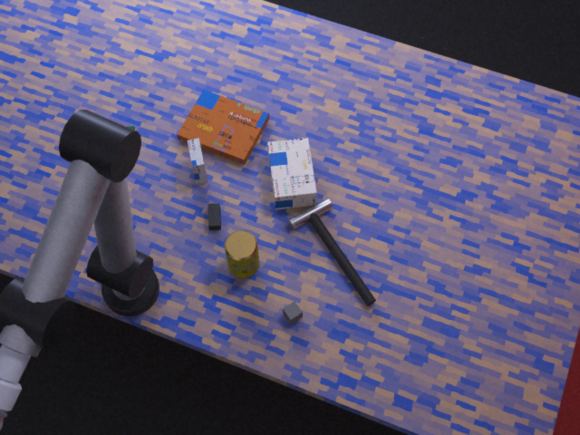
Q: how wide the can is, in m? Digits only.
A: 0.07
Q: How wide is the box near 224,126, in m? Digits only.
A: 0.19
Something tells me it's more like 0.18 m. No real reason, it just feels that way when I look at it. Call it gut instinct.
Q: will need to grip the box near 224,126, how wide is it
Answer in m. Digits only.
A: 0.19
